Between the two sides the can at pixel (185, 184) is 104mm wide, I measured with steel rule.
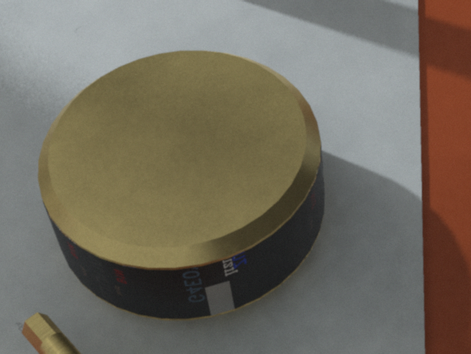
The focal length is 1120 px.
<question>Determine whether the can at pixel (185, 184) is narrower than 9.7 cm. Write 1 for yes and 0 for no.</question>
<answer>0</answer>
